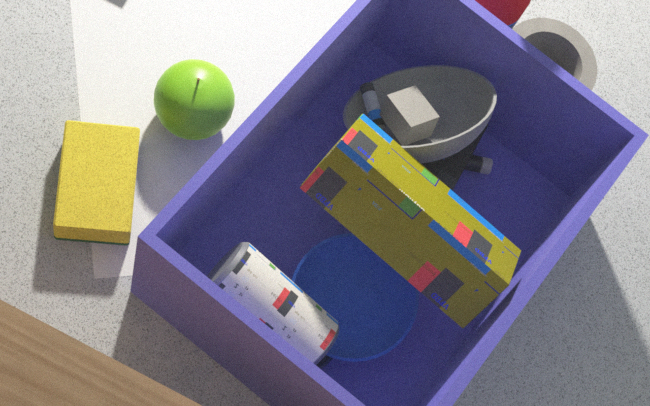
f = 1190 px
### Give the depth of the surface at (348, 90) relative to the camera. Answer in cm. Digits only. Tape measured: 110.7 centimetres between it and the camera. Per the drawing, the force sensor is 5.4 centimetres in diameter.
110.7

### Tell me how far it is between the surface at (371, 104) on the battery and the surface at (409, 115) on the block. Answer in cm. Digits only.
4.6

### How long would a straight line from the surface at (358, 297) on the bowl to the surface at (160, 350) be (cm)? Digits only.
17.2

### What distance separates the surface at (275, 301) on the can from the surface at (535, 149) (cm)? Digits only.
31.4

